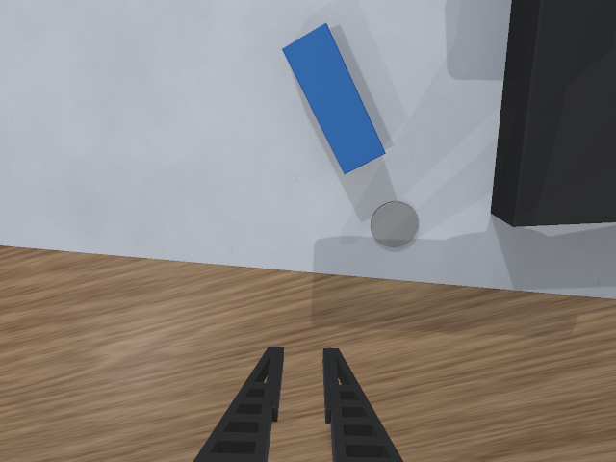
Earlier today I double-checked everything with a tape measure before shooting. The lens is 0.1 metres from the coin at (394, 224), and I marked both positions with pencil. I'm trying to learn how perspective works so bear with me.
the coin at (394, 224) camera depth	0.1 metres
